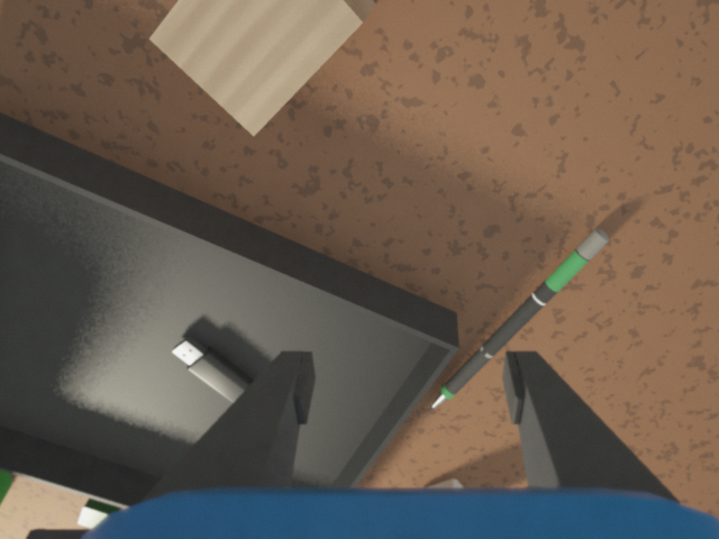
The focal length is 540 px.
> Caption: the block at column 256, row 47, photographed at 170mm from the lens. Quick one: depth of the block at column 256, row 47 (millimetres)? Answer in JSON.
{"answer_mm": 170}
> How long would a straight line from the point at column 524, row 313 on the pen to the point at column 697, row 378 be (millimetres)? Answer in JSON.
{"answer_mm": 112}
